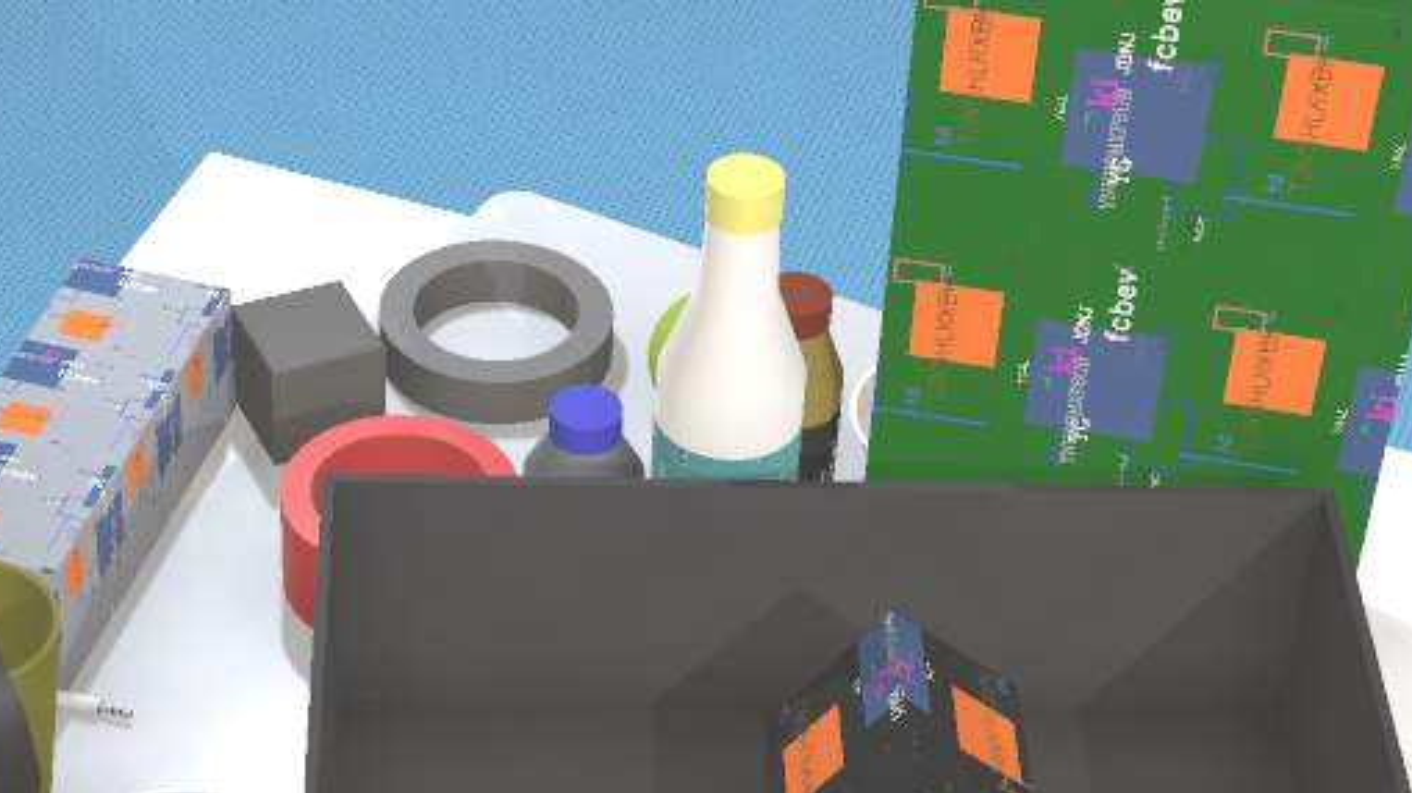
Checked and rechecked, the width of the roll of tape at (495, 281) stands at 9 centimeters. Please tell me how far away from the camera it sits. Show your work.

Physical size ≈ 9.0 cm (your figure)
Edge pixels: (381, 332), (611, 332)
Apparent size = 611 - 381 = 230 px
Focal length ≈ 3680 px
Distance = focal length · physical size / apparent size = 3680 · 9.0 / 230 = 144.0 cm
